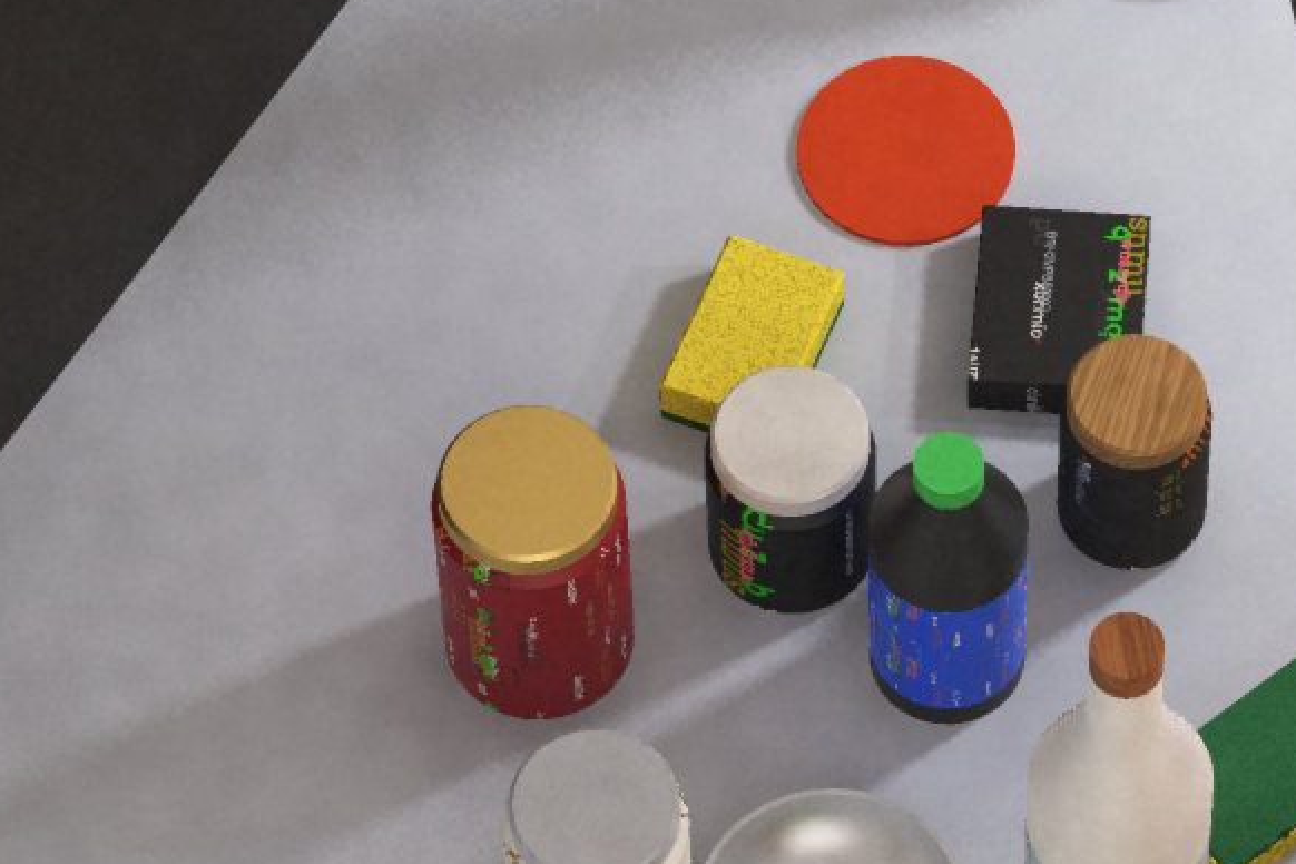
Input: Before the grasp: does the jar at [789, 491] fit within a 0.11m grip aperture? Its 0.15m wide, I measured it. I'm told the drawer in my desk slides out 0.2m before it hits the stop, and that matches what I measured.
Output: Nope.
